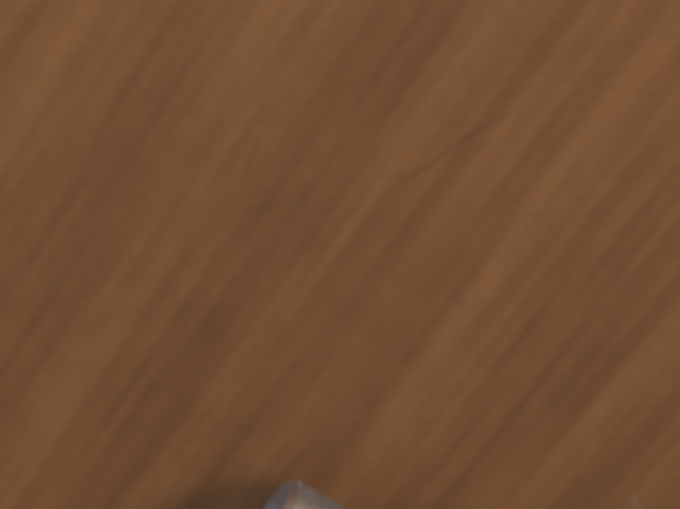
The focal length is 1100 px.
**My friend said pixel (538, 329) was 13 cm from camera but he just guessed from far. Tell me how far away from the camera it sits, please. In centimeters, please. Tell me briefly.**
Looks like 17.3 cm.

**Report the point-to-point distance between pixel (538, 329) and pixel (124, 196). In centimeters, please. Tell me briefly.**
roughly 6.7 cm

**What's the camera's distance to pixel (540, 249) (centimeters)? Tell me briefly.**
Maybe 16.8 cm.

